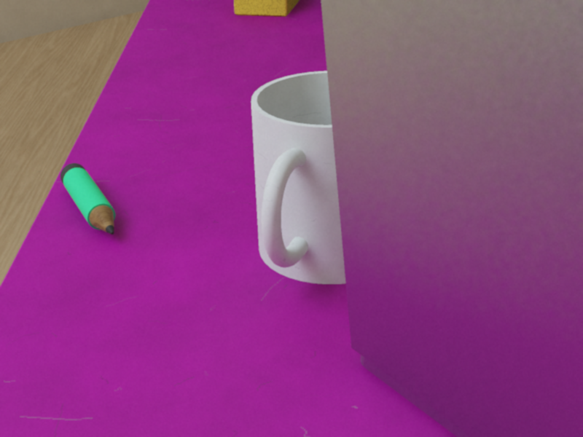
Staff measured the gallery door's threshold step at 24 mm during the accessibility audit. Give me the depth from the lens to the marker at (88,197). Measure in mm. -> 584
